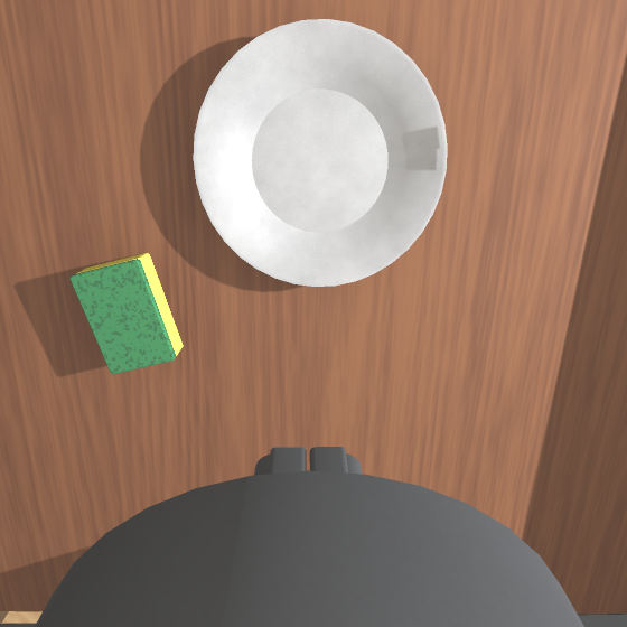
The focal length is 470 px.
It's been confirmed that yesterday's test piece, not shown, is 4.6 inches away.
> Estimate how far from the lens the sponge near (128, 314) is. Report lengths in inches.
14.2 inches.
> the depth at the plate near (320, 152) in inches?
13.7 inches.
